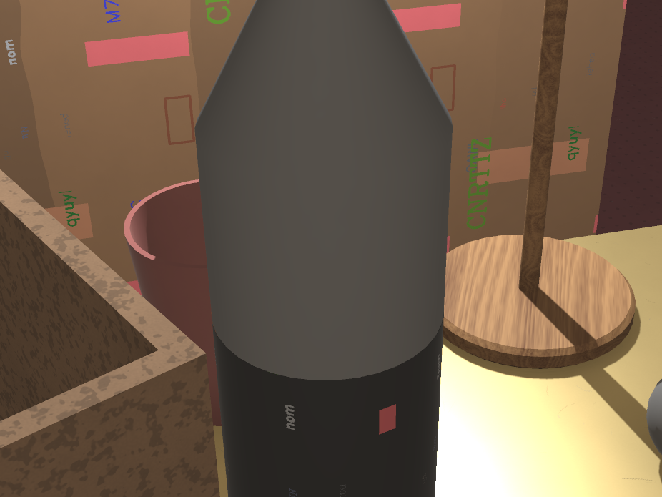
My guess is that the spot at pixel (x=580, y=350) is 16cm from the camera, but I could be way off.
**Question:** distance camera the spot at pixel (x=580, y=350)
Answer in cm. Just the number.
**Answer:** 63

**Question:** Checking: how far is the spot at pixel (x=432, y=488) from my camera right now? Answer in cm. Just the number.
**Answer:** 46

